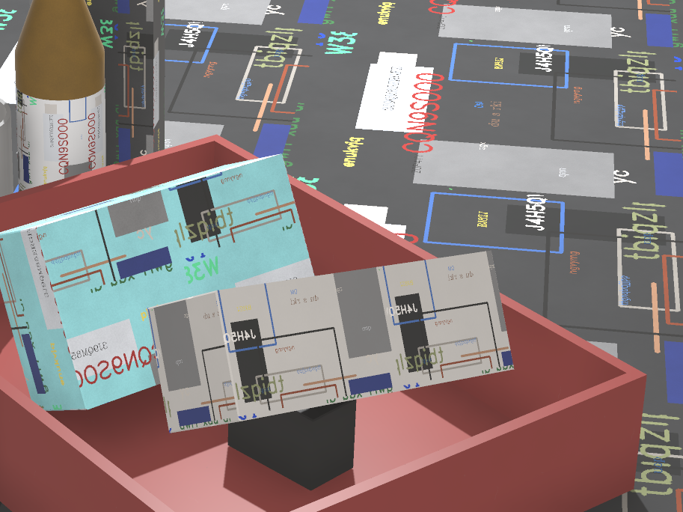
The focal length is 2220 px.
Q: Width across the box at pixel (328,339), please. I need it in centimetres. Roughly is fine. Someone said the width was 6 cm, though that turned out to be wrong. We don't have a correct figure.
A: 7
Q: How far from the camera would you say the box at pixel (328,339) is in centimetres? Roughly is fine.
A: 117
